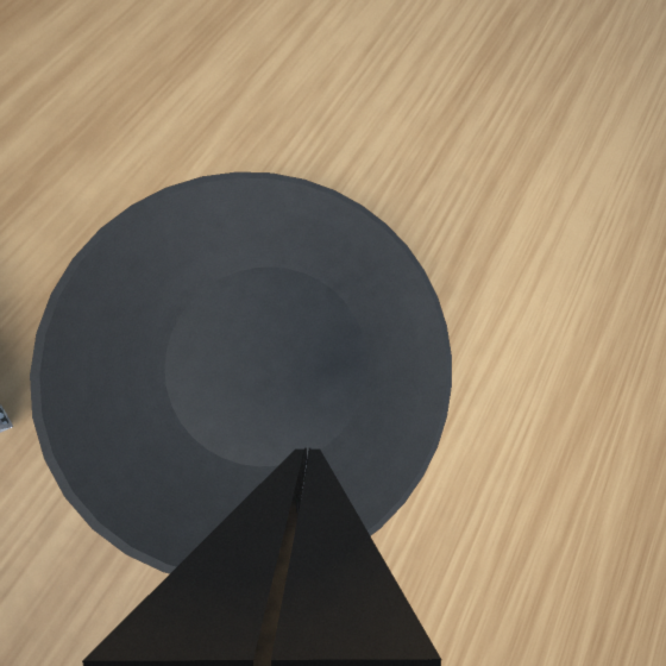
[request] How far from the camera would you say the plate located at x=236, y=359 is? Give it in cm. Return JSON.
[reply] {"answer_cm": 14.6}
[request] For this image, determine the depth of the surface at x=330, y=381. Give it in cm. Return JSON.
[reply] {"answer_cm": 15.7}
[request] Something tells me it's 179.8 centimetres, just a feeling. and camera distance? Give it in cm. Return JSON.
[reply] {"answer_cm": 15.7}
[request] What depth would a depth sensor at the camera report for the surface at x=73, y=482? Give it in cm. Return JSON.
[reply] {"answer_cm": 10.9}
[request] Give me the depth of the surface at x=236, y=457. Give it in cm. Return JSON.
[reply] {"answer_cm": 14.2}
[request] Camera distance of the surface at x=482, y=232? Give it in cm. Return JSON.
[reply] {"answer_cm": 19.6}
